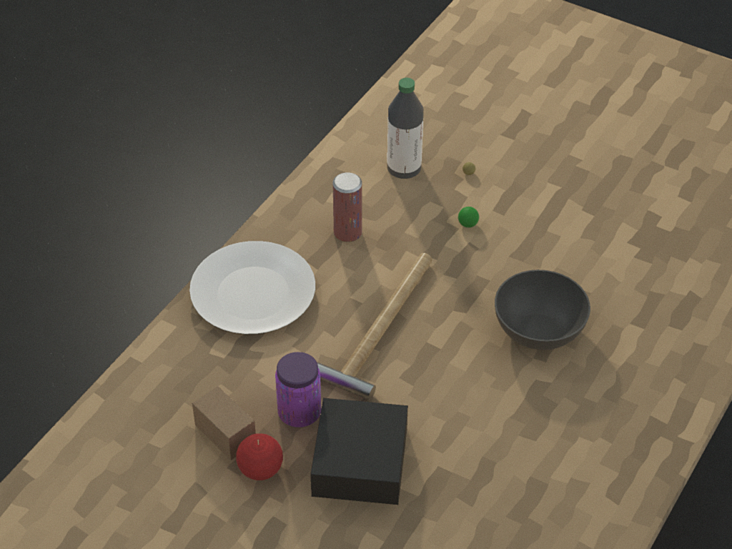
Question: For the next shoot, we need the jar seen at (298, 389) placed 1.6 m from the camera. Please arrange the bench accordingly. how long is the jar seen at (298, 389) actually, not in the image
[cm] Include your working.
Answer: Distance ~ 233.6 cm
Edge pixels: (296, 351), (300, 426)
Size in pixels = sqrt((300 - 296)**2 + (426 - 351)**2) = 75 px
Focal length ~ 1430 px
True size = distance * size in pixels / focal length = 233.6 * 75 / 1430 = 12.3 cm
